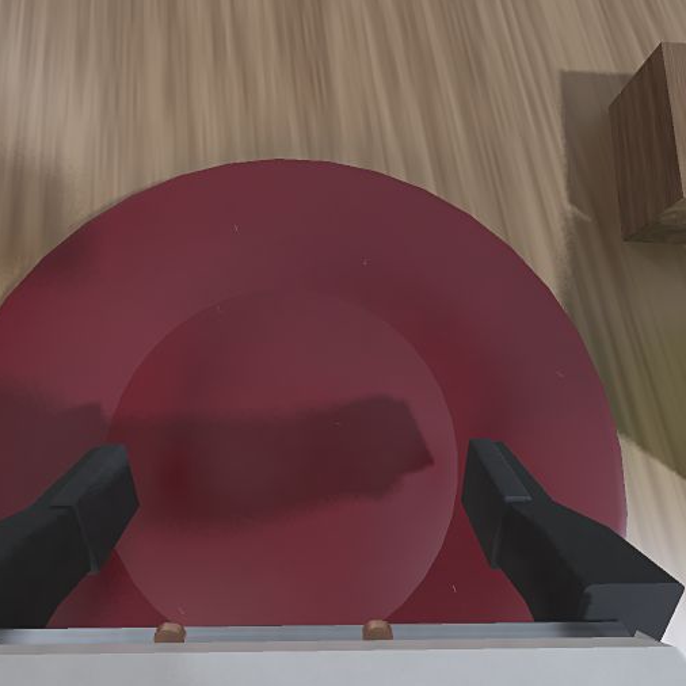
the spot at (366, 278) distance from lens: 6 in
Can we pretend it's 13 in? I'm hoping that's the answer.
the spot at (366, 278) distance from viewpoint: 6 in
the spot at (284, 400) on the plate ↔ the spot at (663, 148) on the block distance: 7 in
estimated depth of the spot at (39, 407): 5 in
